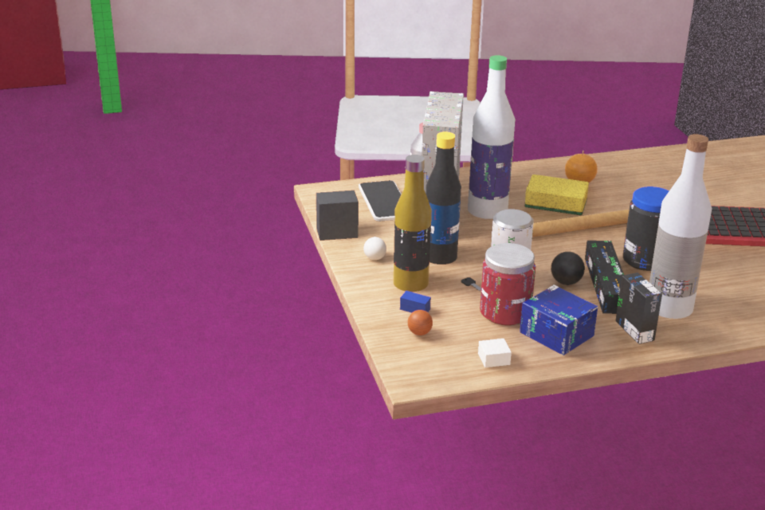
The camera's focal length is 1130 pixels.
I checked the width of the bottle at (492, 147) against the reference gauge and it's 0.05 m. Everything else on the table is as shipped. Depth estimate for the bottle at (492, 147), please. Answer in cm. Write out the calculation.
True size = 5.0 cm (your figure)
Edge pixels: (472, 135), (513, 138)
Size in pixels = sqrt((513 - 472)^2 + (138 - 135)^2) = 41 px
Distance = focal length * true size / size in pixels = 1130 * 5.0 / 41 = 137.8 cm
